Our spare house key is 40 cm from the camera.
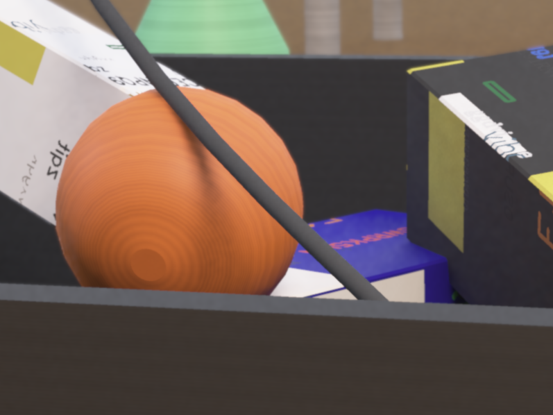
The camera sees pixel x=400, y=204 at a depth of 74 cm.
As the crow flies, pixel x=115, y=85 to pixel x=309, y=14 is 117 cm.
